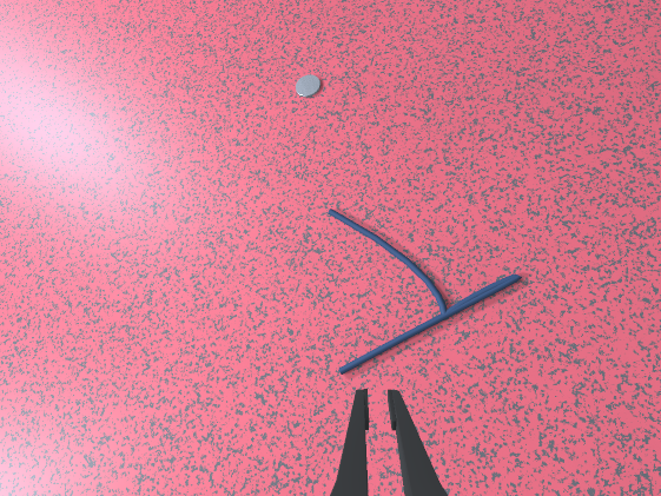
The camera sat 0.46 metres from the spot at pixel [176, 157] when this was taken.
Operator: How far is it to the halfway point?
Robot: 0.23 metres
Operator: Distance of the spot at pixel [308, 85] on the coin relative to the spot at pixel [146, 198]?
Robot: about 0.206 metres
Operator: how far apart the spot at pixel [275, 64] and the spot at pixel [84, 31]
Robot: about 0.289 metres
